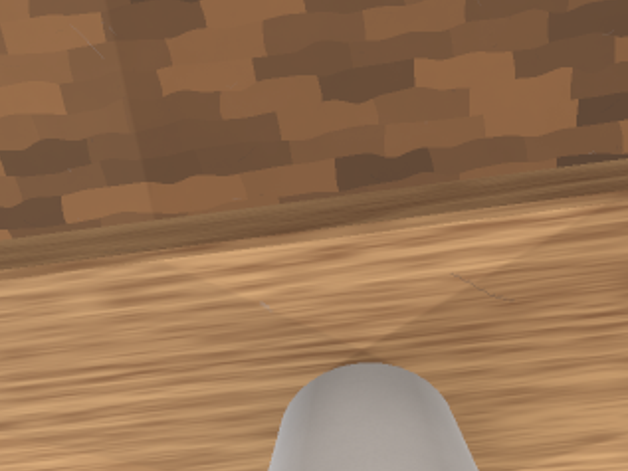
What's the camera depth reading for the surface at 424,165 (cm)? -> 87.8 centimeters
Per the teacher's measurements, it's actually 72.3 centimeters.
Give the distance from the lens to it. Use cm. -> 72.3 centimeters
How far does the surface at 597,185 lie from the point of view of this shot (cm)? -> 17.3 centimeters
